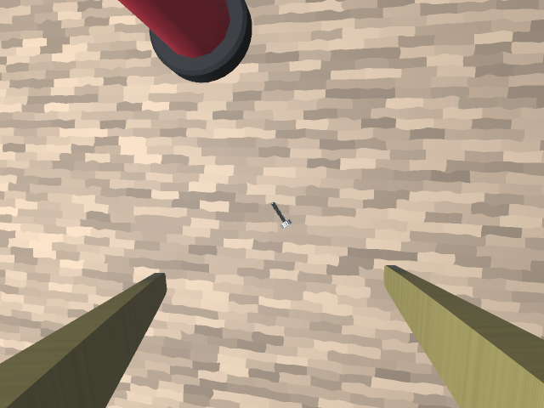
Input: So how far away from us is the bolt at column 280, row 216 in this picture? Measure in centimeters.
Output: 26.8
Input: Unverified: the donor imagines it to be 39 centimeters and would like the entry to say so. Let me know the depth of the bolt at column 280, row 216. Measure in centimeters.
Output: 26.8
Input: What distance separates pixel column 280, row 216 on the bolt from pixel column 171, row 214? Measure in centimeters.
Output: 10.6
